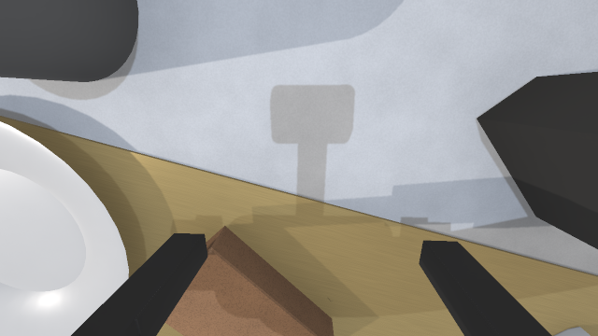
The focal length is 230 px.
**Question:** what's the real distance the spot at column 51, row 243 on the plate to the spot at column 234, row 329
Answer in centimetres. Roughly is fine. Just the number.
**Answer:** 12

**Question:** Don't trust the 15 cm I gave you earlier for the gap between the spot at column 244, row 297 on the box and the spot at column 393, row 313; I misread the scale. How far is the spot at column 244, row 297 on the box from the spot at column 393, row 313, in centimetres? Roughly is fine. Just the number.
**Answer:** 10

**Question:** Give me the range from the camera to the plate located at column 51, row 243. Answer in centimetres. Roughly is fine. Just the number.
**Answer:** 13

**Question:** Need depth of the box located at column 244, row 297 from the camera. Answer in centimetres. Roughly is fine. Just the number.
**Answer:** 12

